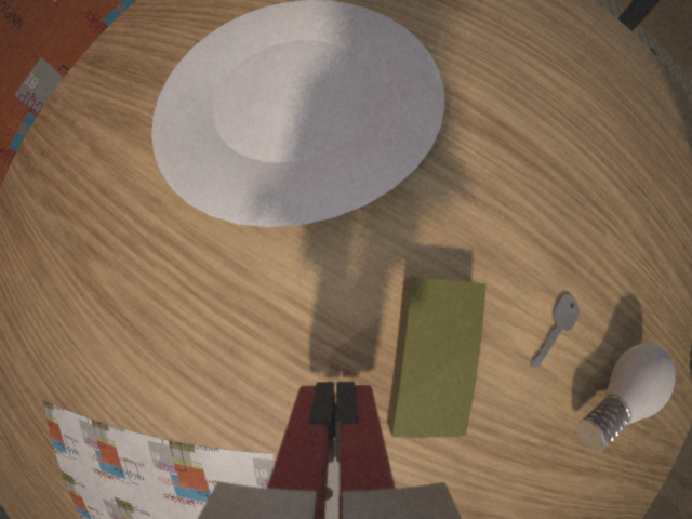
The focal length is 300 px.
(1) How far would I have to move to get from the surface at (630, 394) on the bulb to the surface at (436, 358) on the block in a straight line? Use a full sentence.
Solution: The surface at (630, 394) on the bulb and the surface at (436, 358) on the block are 5.2 inches apart.
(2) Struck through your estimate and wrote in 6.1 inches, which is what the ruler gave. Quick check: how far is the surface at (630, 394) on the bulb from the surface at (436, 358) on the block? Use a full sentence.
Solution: In the real scene, the surface at (630, 394) on the bulb and the surface at (436, 358) on the block are separated by 6.1 inches, point to point.
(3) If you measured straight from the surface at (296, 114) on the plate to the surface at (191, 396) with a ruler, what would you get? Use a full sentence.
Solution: The surface at (296, 114) on the plate and the surface at (191, 396) are 8 inches apart.
